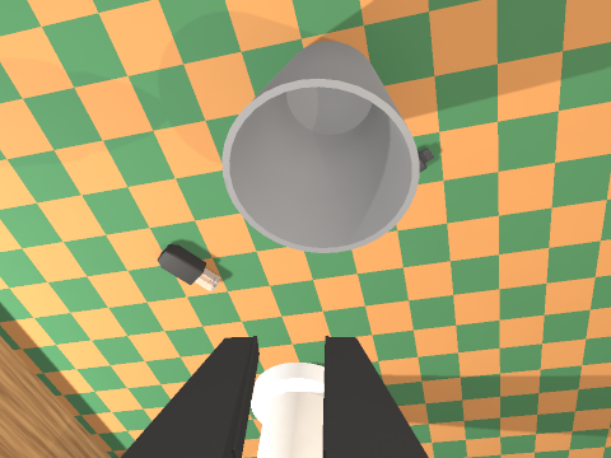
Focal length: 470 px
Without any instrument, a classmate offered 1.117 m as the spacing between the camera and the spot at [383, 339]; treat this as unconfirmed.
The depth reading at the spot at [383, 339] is 0.392 m.
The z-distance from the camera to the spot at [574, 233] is 0.315 m.
